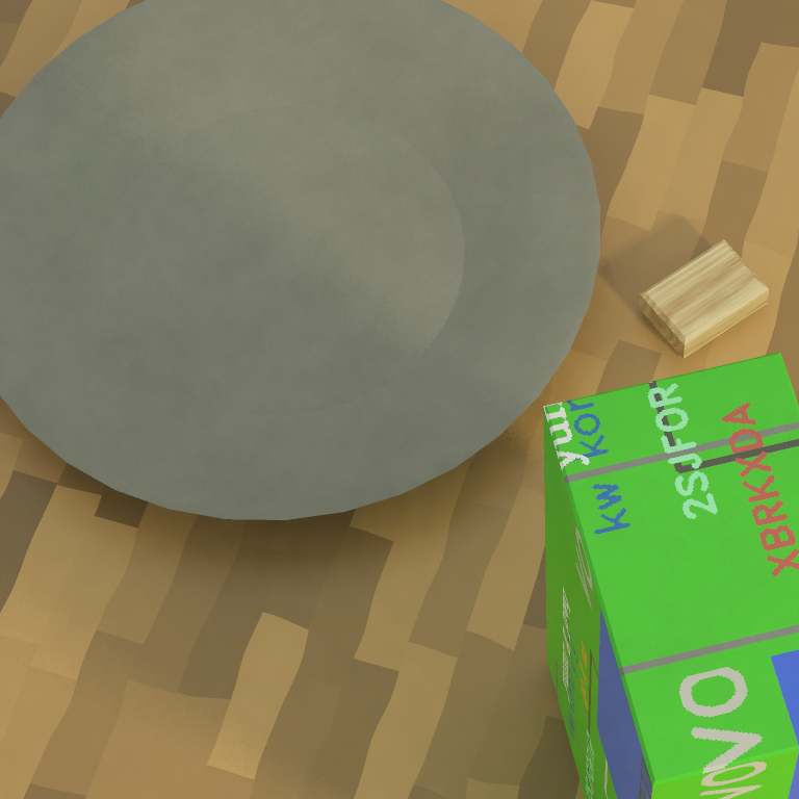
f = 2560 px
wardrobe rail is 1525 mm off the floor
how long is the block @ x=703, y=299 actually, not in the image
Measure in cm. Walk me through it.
Distance ≈ 80.9 cm
Endpoints: (658, 329), (749, 267)
Size in pixels = √((749 − 658)² + (329 − 267)²) = 110 px
True size = distance × size in pixels / focal length = 80.9 × 110 / 2560 = 3.5 cm
